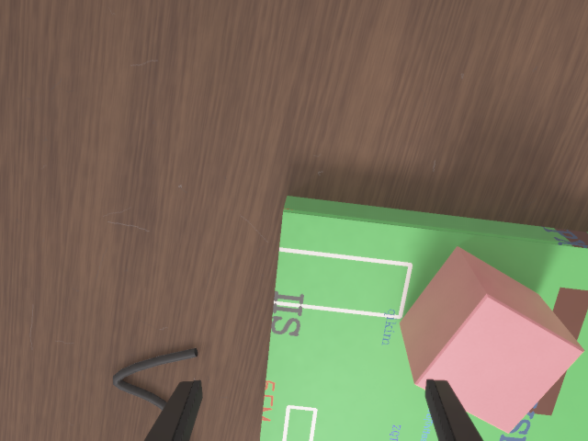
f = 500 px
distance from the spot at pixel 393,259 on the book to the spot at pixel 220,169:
3.2 inches
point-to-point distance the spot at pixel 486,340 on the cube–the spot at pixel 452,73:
4.1 inches
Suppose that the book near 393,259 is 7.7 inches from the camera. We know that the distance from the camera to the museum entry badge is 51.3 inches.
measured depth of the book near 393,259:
7.7 inches
